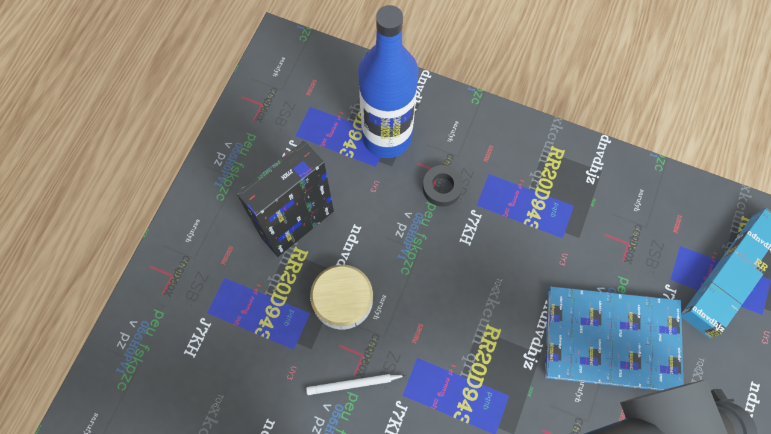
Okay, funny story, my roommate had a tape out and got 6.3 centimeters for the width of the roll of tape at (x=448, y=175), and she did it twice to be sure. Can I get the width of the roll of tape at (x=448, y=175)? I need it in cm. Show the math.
True span = 6.3 cm, as given
Answer: 6.3 cm
